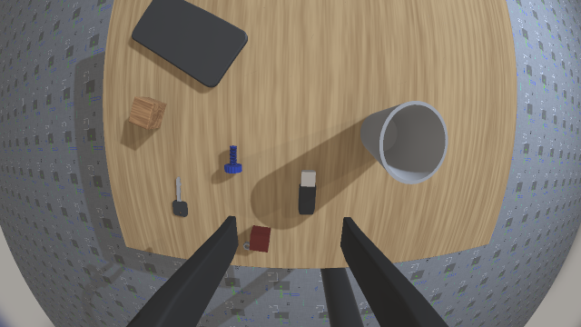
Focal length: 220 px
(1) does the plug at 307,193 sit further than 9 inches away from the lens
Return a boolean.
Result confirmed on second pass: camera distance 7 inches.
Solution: false
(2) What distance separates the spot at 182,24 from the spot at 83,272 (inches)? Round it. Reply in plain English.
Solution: Measured point to point, the spot at 182,24 and the spot at 83,272 are 64 inches apart.
